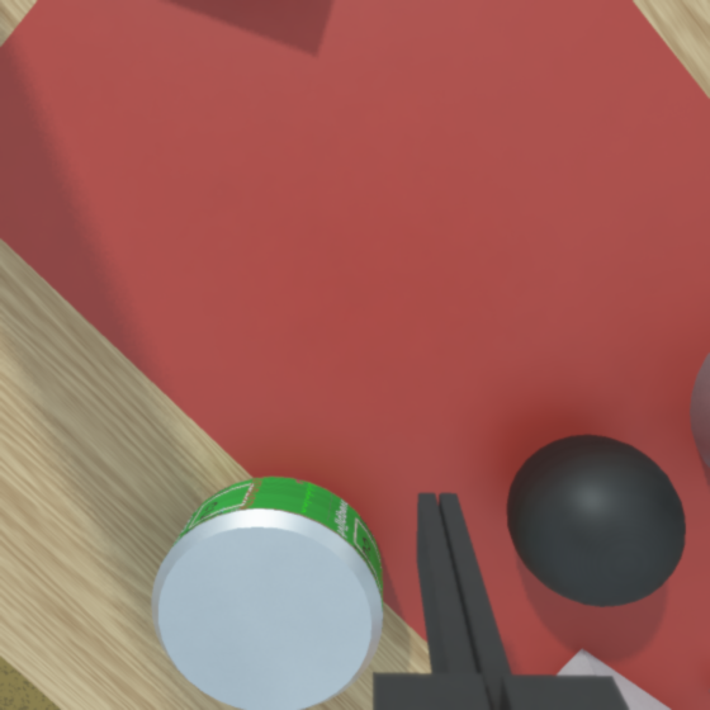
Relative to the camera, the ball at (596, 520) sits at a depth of 6.7 in.
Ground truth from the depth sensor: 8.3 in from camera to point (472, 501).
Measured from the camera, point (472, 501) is 8.3 in away.
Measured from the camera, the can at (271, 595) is 7.3 in away.
